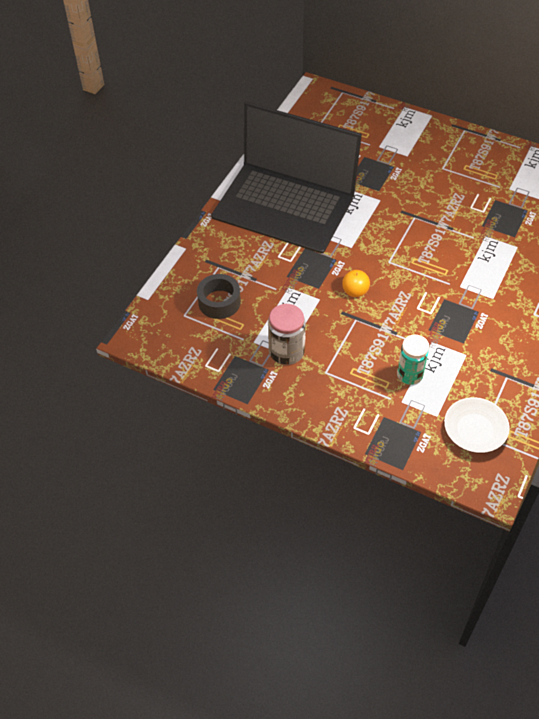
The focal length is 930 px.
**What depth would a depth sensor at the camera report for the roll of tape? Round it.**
2.4 metres

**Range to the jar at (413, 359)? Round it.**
2.1 metres

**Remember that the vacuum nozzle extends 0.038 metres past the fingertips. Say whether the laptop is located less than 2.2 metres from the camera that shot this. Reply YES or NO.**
NO

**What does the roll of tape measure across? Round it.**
0.1 metres

